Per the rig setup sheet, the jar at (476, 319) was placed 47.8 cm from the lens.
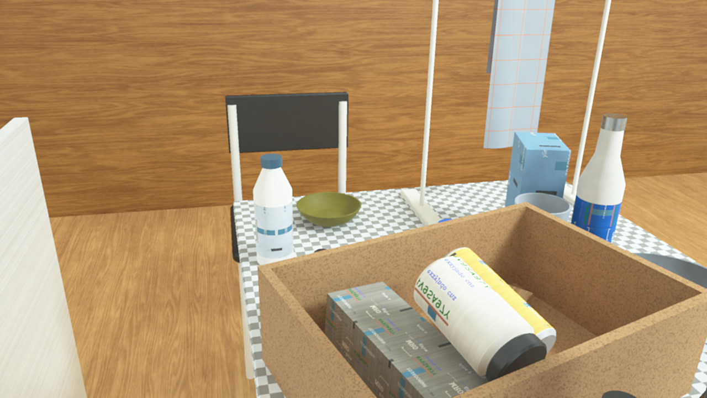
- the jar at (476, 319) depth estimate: 47.8 cm
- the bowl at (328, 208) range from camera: 100.8 cm
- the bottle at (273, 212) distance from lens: 79.1 cm
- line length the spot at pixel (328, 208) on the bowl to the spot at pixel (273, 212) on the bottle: 22.7 cm
